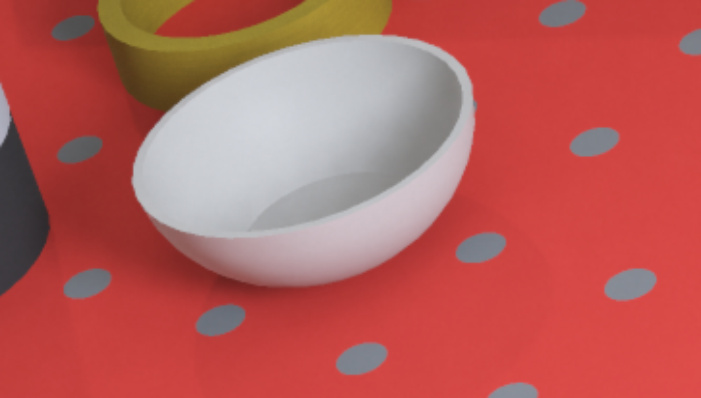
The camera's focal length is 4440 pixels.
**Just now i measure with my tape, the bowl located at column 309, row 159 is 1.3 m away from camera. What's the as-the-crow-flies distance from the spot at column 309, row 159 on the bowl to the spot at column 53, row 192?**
0.1 m.

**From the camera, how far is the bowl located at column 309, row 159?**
1.3 m.

